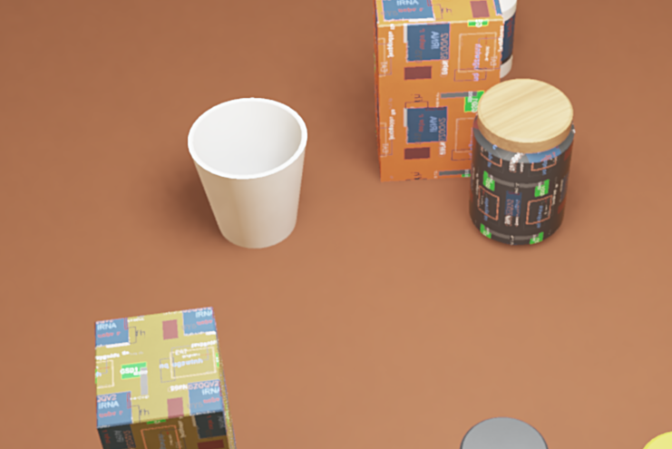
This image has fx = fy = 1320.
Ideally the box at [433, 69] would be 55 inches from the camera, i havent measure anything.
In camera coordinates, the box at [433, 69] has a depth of 41 inches.
